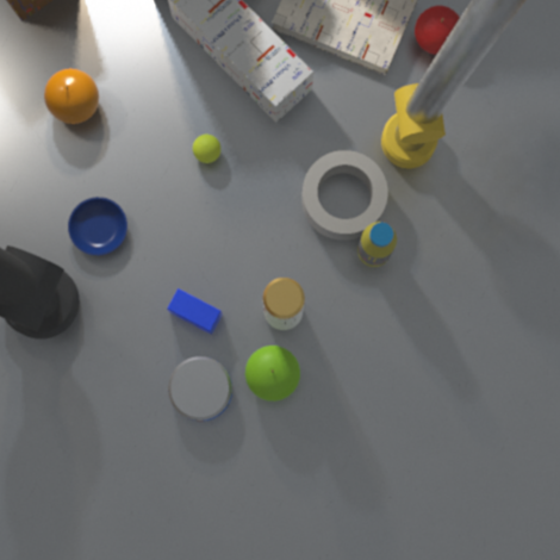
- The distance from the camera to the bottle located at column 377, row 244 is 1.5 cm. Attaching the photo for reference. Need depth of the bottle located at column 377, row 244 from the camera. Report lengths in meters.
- That 1.5 cm doesn't fit this picture. I'd estimate 1.49 m.
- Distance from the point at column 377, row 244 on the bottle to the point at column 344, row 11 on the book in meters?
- 0.36 m
